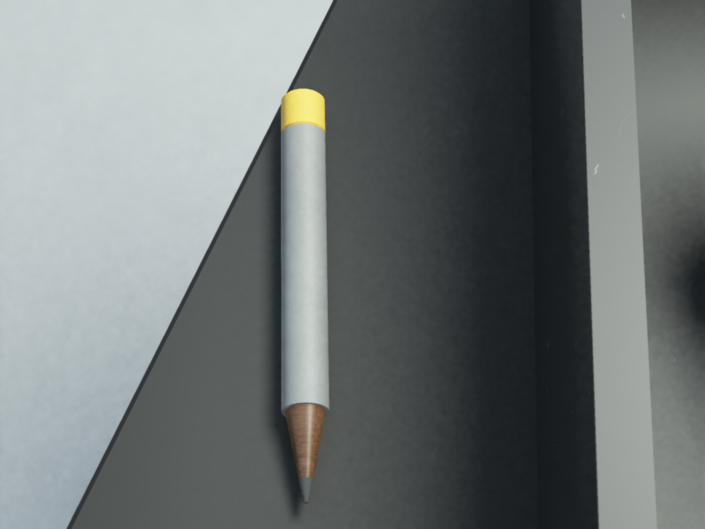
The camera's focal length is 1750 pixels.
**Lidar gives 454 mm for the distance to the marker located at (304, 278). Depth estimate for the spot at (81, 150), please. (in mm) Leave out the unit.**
1159

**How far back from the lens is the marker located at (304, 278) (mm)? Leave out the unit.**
454

